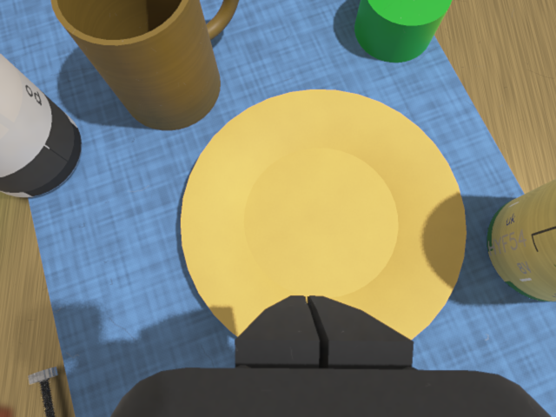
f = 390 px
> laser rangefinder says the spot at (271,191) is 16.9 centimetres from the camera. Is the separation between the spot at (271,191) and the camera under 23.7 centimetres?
Yes.
